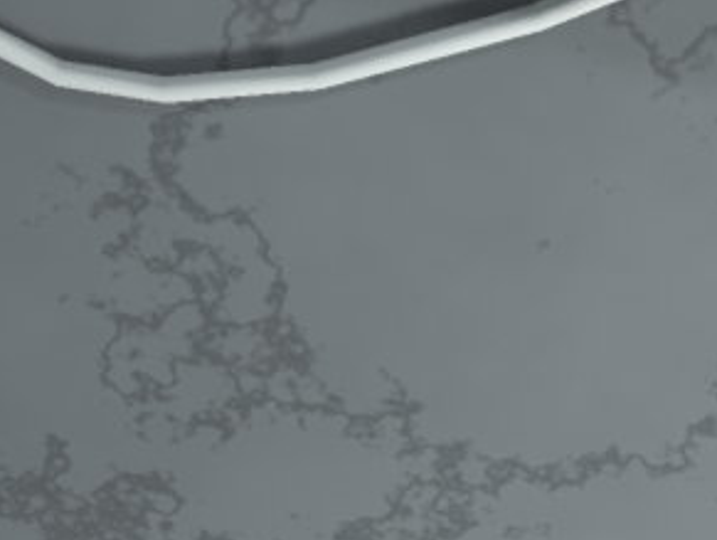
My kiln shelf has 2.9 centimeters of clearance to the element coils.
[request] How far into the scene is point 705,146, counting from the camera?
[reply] Depth: 31.6 centimeters.
